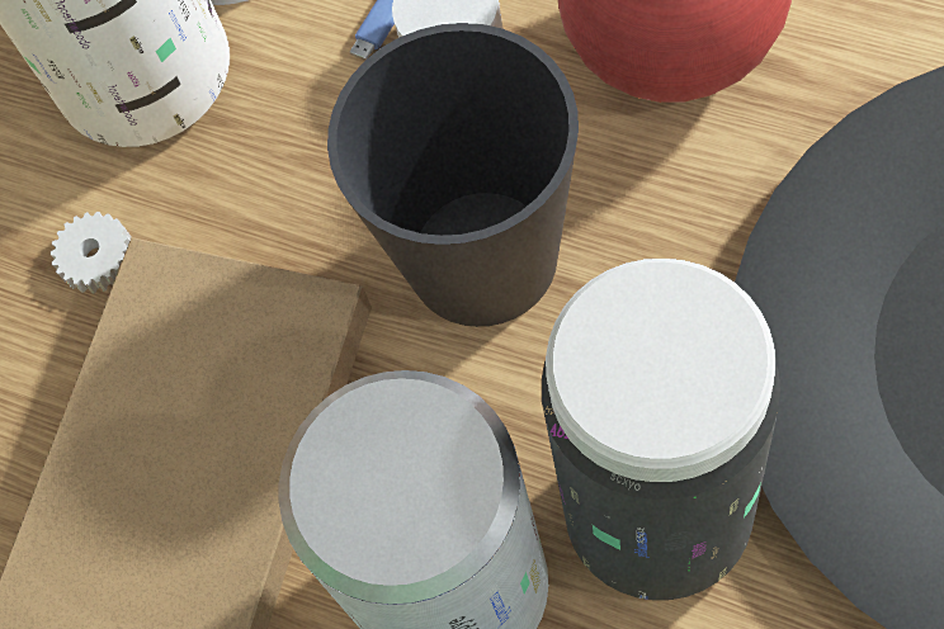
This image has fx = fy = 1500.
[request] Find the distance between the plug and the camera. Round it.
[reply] 59 cm.
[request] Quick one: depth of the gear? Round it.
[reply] 57 cm.
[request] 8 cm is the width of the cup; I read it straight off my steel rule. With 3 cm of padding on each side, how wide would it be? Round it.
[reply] 14 cm.
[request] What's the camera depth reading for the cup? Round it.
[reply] 57 cm.
